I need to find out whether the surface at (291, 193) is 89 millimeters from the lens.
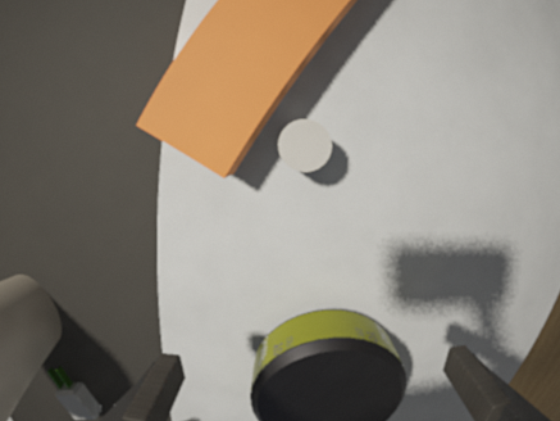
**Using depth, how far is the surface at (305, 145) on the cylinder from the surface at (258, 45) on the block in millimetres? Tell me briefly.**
That's roughly 45 millimeters.

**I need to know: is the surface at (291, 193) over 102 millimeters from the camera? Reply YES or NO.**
YES

